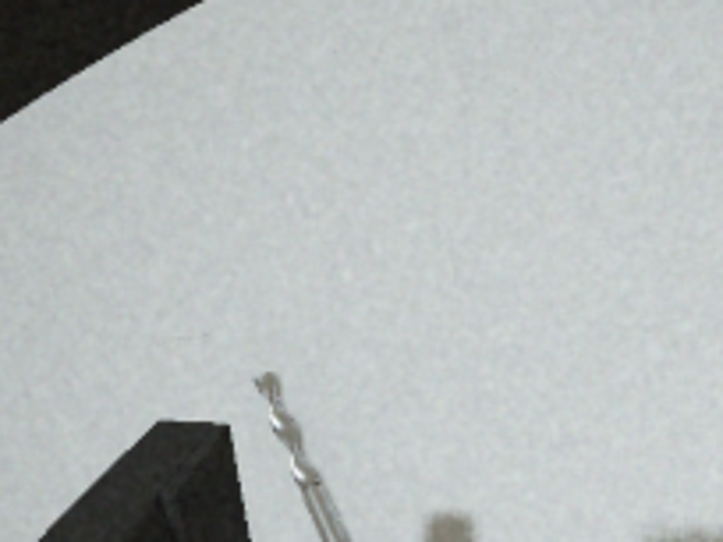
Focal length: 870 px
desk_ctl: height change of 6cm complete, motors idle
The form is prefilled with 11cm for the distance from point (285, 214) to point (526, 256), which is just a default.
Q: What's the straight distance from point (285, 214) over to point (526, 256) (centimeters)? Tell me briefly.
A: Close to 9.3 cm.
